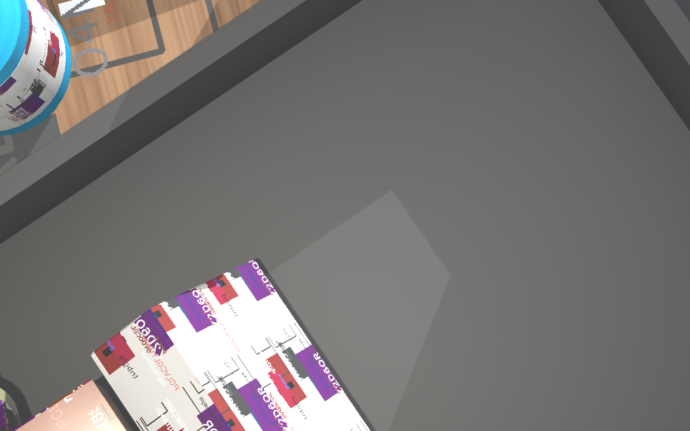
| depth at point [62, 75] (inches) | 30.4 |
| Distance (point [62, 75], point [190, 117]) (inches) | 2.4 |
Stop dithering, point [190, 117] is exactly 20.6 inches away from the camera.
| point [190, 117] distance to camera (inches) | 20.6 |
